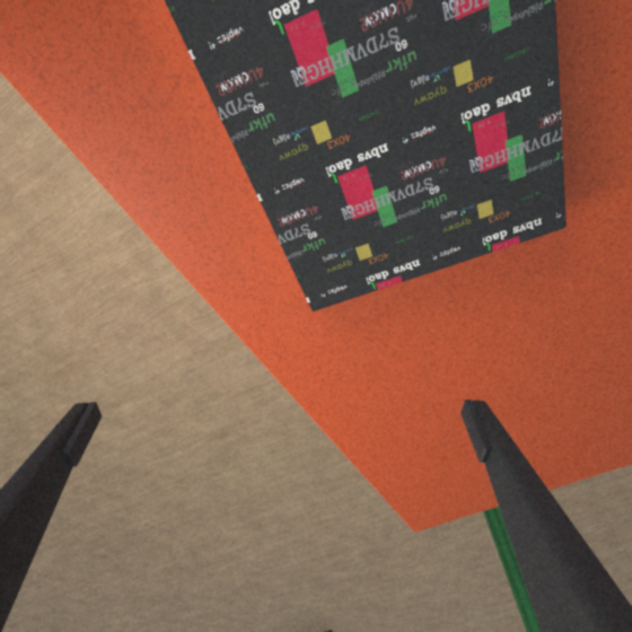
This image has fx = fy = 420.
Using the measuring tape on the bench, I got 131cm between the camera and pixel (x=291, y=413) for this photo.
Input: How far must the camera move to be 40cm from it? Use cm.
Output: 91cm.
